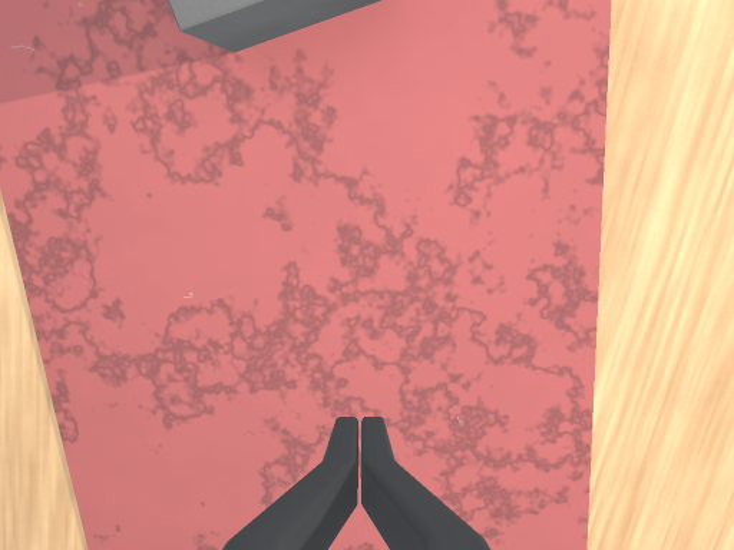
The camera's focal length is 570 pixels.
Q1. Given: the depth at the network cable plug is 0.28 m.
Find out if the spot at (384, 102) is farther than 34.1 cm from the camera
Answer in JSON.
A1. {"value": false}

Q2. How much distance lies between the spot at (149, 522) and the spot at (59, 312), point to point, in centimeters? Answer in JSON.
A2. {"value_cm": 11.2}

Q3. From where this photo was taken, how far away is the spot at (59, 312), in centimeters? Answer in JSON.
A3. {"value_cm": 25}

